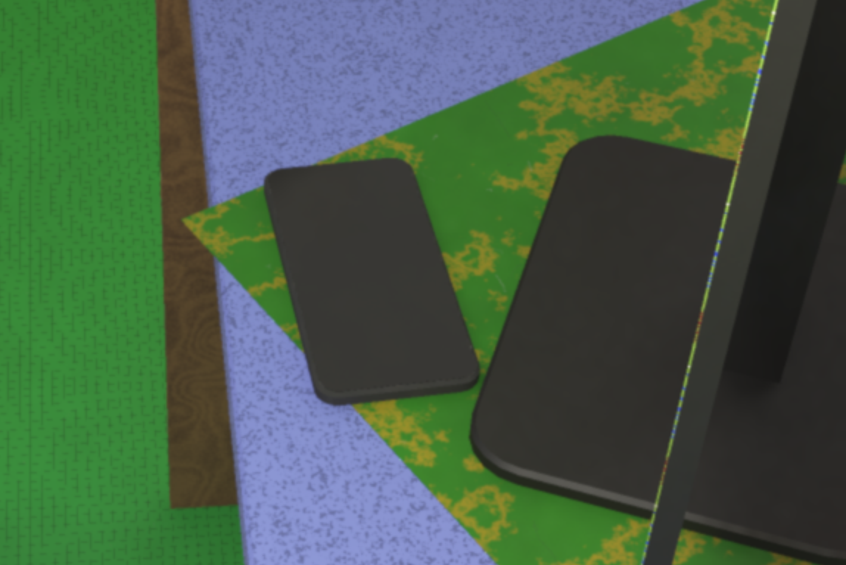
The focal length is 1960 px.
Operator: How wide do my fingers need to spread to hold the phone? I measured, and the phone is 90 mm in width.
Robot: 90 mm.
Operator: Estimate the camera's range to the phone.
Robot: Roughly 1074 mm.
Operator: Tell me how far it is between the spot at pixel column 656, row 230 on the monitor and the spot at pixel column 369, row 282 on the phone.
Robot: Roughly 168 mm.
